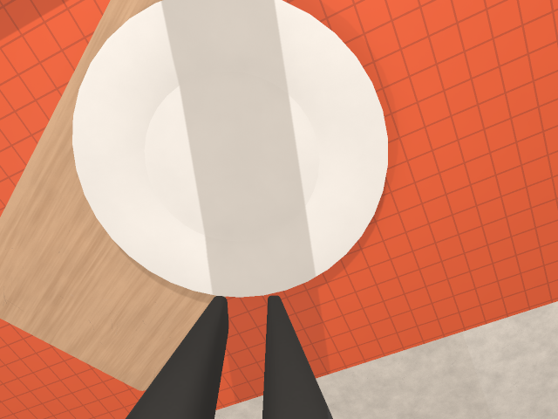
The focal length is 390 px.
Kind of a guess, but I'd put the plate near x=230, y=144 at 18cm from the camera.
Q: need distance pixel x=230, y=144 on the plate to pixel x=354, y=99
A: 10.2cm.
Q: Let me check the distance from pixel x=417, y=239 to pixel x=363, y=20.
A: 18.7cm.
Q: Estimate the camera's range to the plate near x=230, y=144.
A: 31.2cm.
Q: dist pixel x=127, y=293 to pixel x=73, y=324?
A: 7.2cm.
